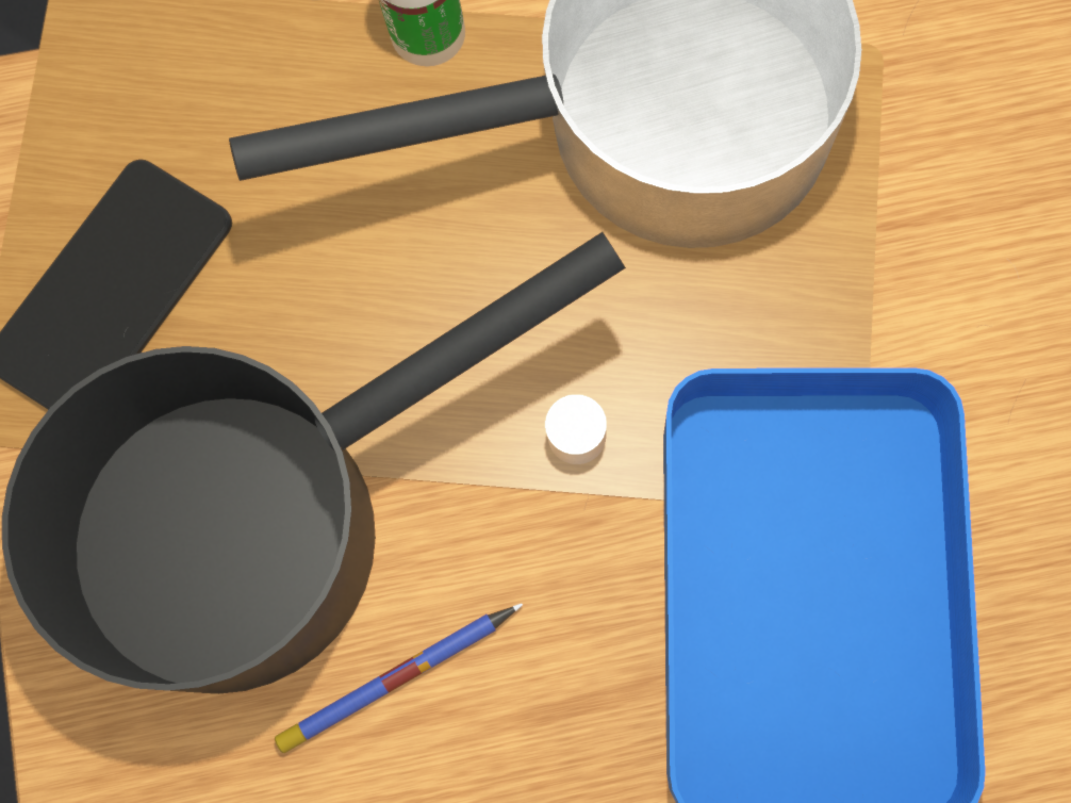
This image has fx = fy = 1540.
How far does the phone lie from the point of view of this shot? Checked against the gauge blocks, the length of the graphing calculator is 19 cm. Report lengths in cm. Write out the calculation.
Physical span ~ 14.8 cm
Edges: (28, 397), (189, 186)
Apparent span = sqrt((189 - 28)**2 + (397 - 186)**2) = 265 px
Depth = focal length * physical span / apparent span = 1540 * 14.8 / 265 = 86.0 cm
